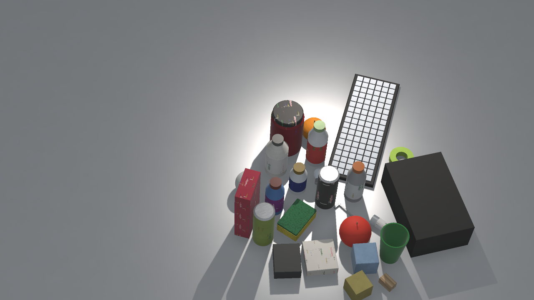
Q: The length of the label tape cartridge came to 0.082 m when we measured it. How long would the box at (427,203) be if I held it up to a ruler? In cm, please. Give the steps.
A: Depth: about 246.5 cm
Edges: (409, 158), (445, 249)
Apparent size = sqrt((445 - 409)^2 + (249 - 158)^2) = 98 px
Focal length: about 970 px
Physical size = depth * apparent size / focal length = 246.5 * 98 / 970 = 24.9 cm
